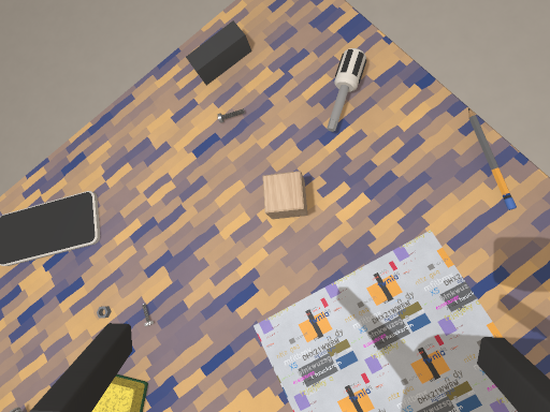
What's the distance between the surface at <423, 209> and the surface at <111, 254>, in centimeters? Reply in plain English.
Between the surface at <423, 209> and the surface at <111, 254>, the distance is 36.2 cm.
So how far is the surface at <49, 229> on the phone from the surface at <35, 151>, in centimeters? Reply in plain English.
The surface at <49, 229> on the phone and the surface at <35, 151> are 132.9 cm apart.
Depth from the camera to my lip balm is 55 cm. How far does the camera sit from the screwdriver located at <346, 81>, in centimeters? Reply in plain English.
The screwdriver located at <346, 81> sits 37.6 cm from the camera.
